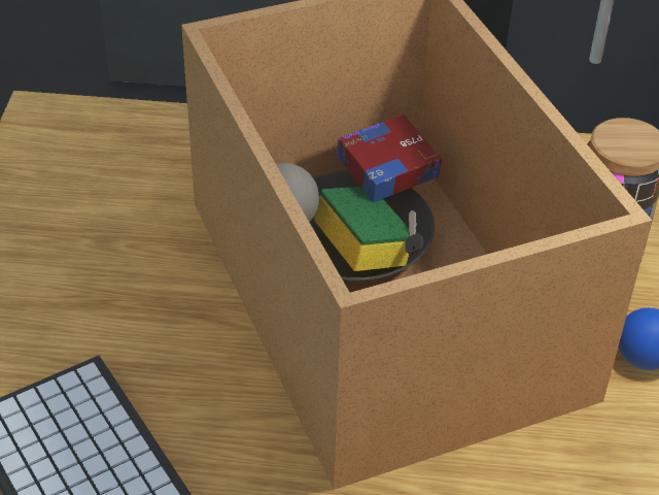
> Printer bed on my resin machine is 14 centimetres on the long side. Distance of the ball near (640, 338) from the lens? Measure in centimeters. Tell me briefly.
Roughly 111.9 centimetres.
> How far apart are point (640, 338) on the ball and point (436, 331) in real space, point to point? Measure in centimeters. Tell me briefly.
Just about 25.1 centimetres.
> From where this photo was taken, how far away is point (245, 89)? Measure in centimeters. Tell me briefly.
I'd estimate 121.5 centimetres.
